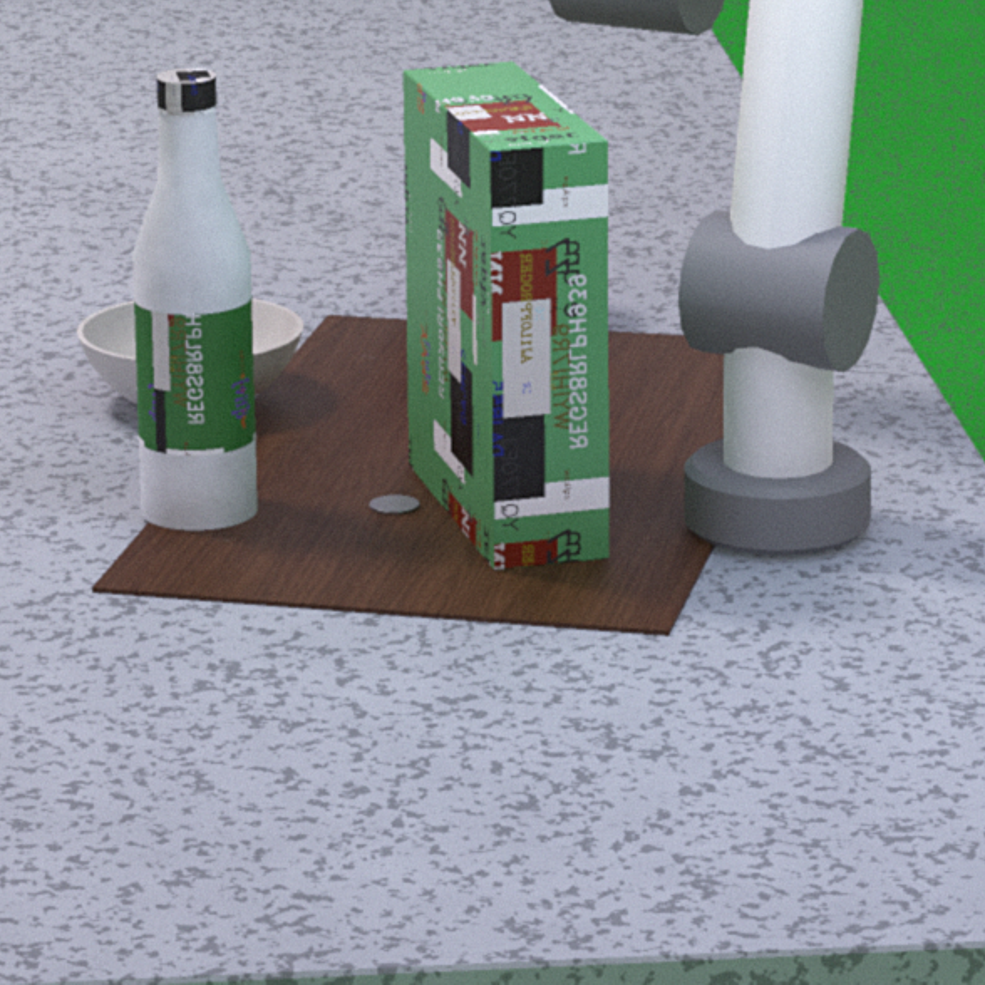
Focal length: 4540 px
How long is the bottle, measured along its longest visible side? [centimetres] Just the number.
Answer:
24
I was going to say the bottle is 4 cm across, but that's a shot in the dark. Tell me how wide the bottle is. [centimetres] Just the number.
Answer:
6
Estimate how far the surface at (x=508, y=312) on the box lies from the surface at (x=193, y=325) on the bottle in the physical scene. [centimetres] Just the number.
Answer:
17
